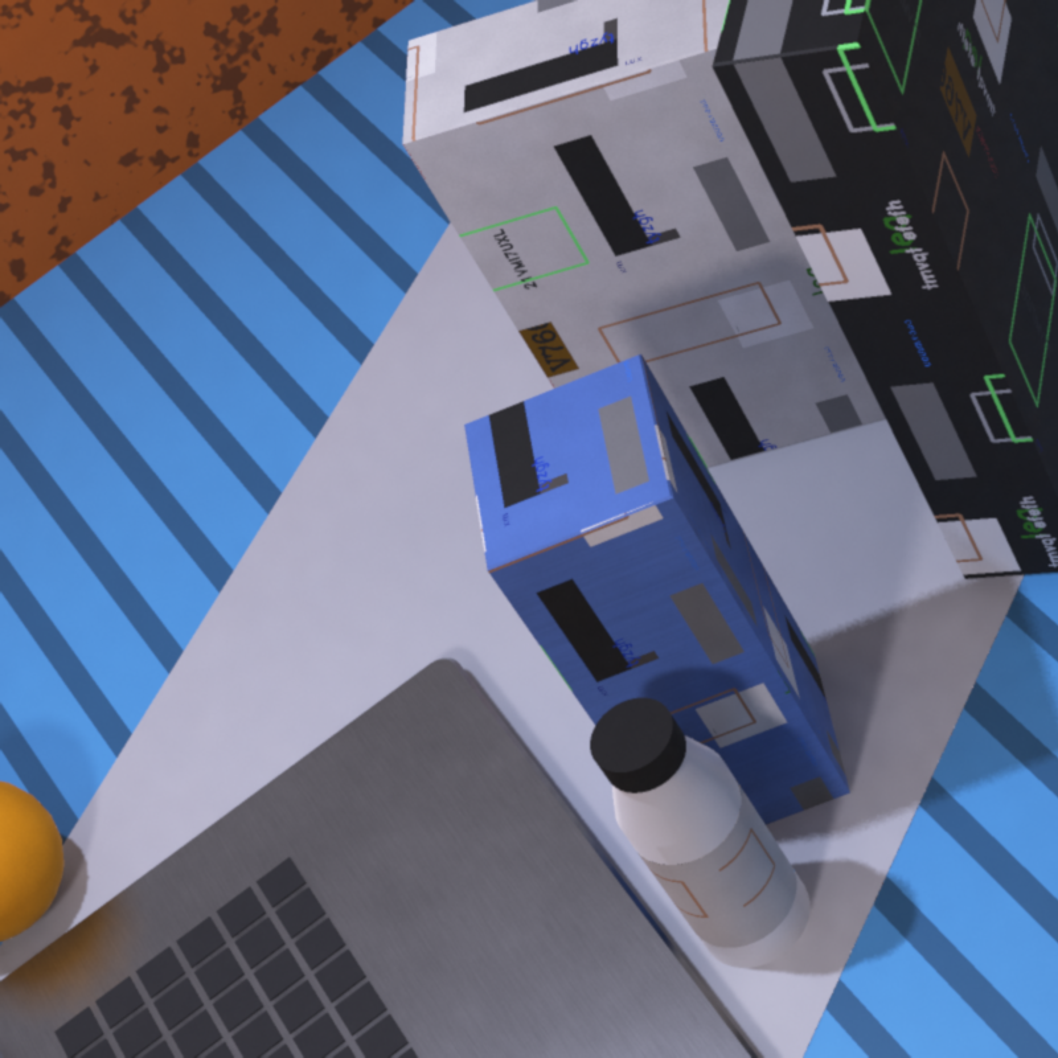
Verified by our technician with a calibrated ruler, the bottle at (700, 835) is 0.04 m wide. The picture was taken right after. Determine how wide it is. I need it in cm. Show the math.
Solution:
Real size = 4.0 cm (given)
No estimate is needed, so the answer is 4.0 cm.
